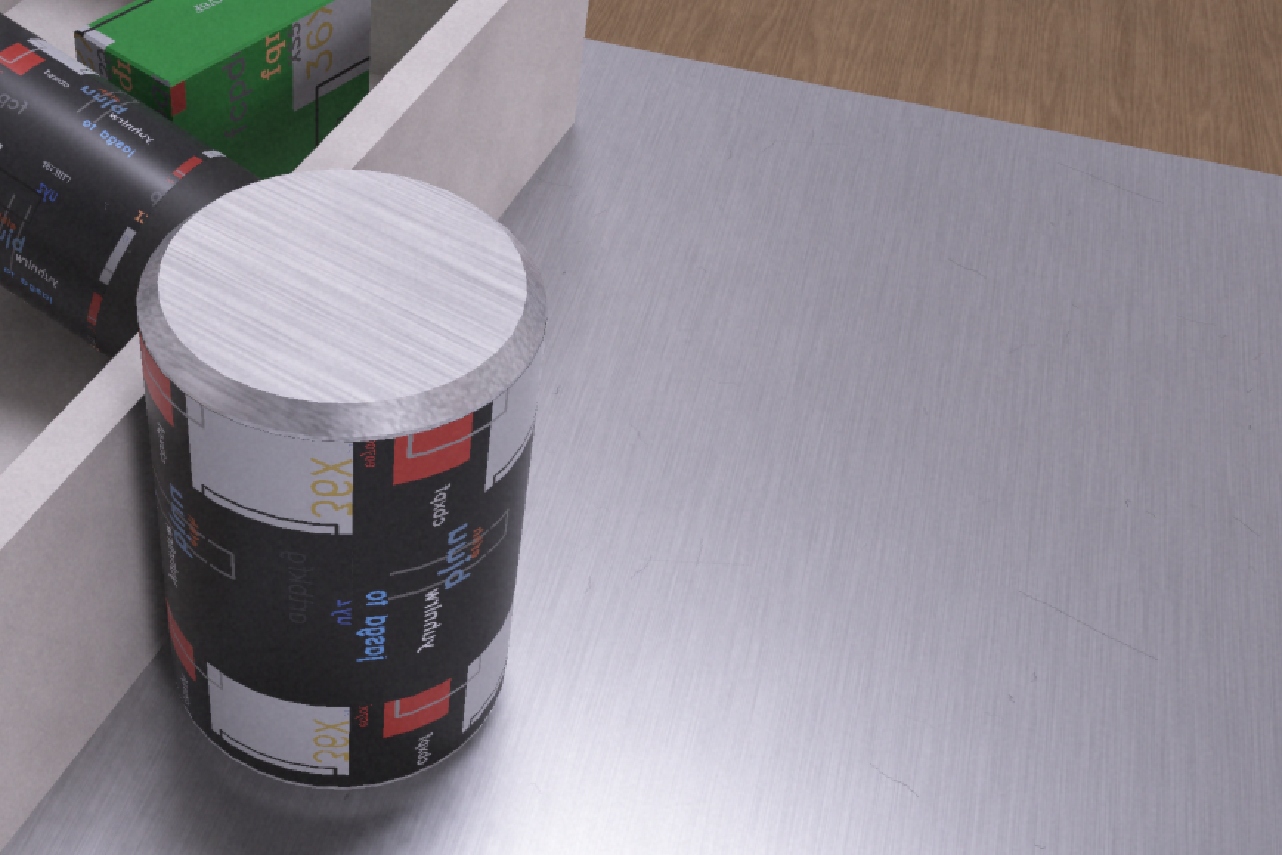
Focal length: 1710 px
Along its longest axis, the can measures 125 mm.
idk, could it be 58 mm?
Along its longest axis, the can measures 125 mm.
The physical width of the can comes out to 70 mm.
